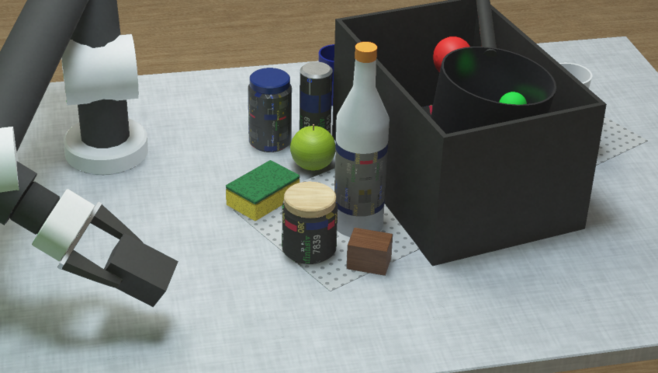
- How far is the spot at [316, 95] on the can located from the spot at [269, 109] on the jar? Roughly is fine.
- 8 centimeters
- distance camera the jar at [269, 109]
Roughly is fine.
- 198 centimeters
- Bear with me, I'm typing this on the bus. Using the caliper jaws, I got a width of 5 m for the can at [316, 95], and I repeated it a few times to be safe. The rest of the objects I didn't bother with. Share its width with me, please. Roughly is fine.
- I think there's been a mix-up: it looks like 5 centimeters, not 5 m.
